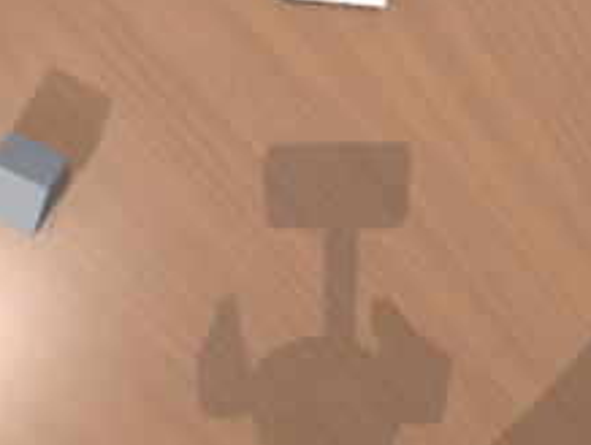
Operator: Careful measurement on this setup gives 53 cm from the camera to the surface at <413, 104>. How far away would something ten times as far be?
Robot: 530 cm
